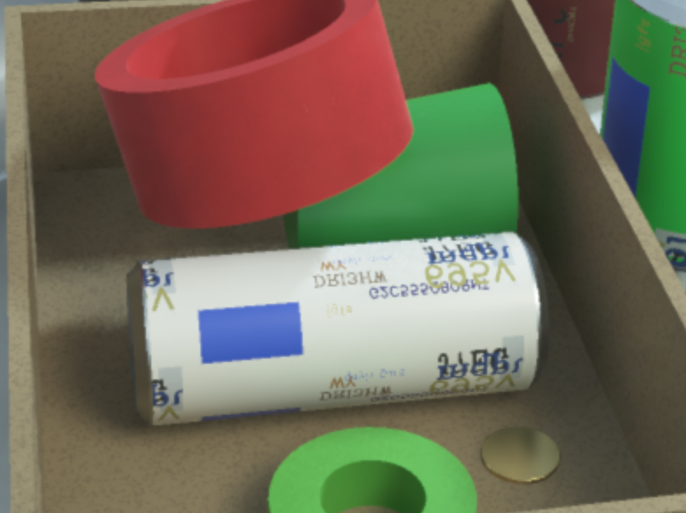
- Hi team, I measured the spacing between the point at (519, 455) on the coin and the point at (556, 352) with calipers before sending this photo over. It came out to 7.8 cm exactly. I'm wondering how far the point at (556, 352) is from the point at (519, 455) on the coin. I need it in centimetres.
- 7.8 cm
